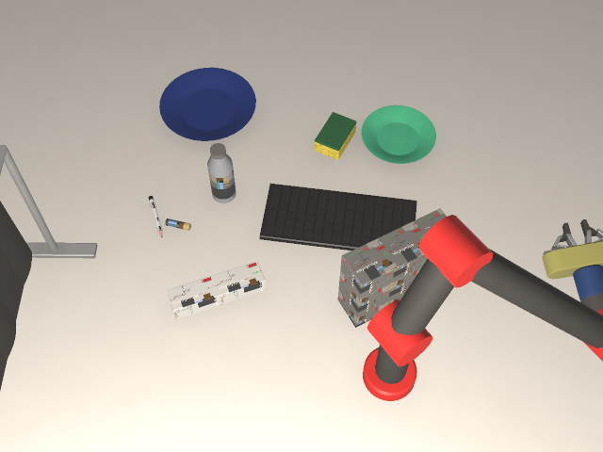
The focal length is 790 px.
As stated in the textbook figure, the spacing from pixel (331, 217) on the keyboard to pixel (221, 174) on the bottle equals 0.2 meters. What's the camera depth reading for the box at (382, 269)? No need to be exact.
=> 1.2 meters
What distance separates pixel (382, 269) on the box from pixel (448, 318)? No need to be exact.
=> 0.2 meters
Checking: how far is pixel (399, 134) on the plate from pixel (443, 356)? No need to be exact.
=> 0.4 meters
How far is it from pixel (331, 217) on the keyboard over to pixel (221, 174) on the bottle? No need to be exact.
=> 0.2 meters
